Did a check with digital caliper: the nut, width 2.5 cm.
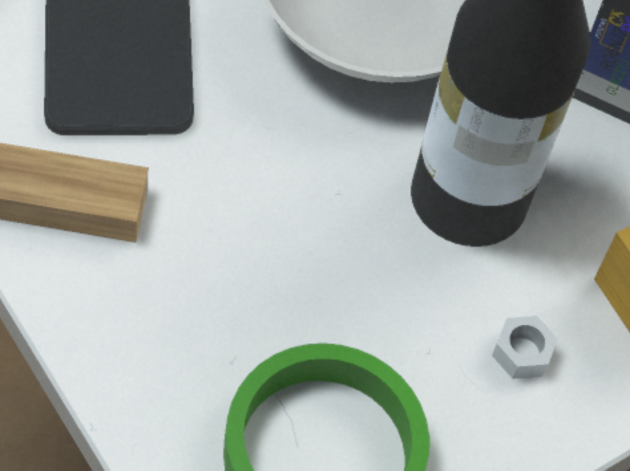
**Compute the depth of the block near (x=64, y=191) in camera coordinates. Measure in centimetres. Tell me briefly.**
Along the camera's viewing axis, the block near (x=64, y=191) is 85.3 cm out.

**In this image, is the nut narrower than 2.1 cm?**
No.

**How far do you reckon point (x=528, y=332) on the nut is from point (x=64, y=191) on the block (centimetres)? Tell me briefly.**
Going straight from point (x=528, y=332) on the nut to point (x=64, y=191) on the block covers 23.2 cm.

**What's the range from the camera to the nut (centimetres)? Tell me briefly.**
Measured from the camera, the nut is 83.5 cm away.

